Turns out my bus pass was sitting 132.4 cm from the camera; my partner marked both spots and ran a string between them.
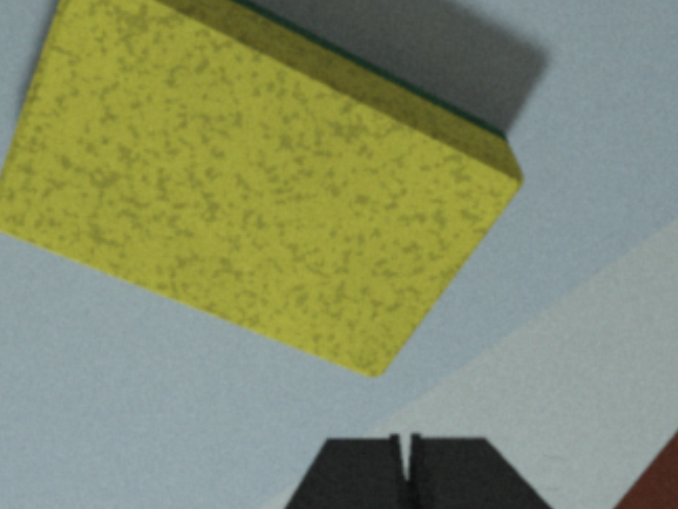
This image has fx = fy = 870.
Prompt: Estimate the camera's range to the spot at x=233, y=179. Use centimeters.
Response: 20.1 centimeters.

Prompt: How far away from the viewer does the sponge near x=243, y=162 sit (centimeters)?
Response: 19.9 centimeters.

